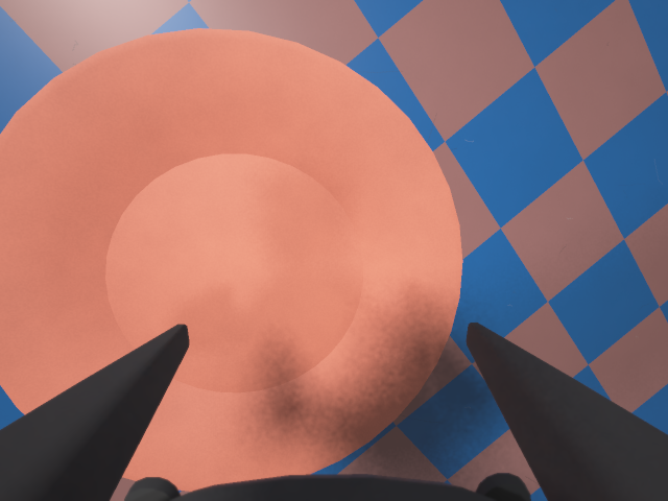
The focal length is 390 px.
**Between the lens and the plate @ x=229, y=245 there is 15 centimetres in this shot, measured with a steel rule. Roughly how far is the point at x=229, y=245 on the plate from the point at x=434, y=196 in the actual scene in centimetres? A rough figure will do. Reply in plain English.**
The point at x=229, y=245 on the plate and the point at x=434, y=196 are 8 centimetres apart.

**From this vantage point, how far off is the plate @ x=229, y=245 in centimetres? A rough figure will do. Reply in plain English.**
The camera is separated from the plate @ x=229, y=245 by 15 centimetres.

